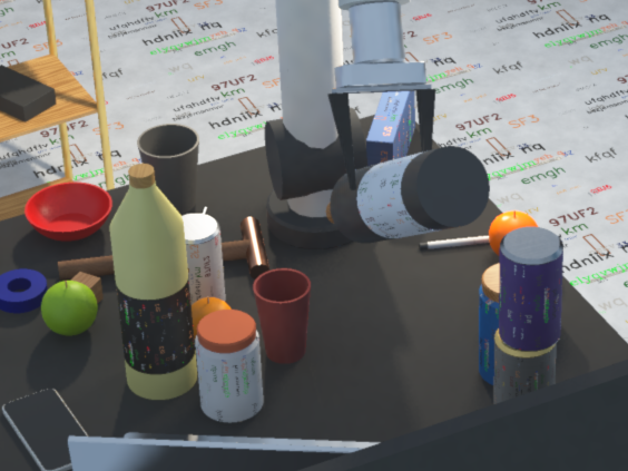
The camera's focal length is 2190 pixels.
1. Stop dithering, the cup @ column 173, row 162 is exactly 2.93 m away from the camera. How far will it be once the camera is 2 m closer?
0.93 m
